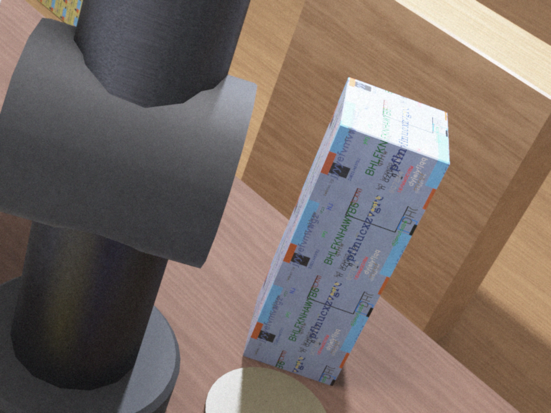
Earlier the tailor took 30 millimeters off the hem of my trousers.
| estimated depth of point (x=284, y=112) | 1908 millimeters |
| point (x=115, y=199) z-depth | 414 millimeters |
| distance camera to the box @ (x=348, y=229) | 552 millimeters |
